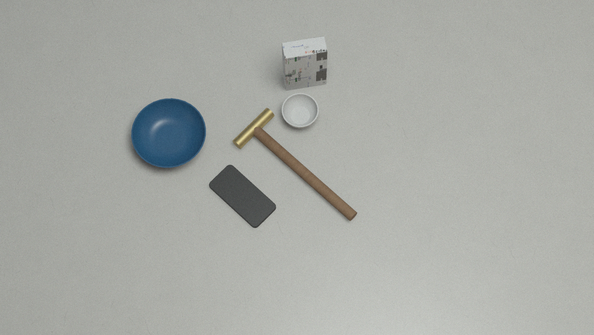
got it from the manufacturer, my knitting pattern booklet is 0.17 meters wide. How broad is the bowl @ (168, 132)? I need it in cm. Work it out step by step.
Distance from the camera ~ 266.8 cm
Opposite edges: (131, 133), (205, 133)
Size in the image = 205 - 131 = 74 px
Focal length ~ 1190 px
Real size = distance from the camera * size in the image / focal length = 266.8 * 74 / 1190 = 16.6 cm
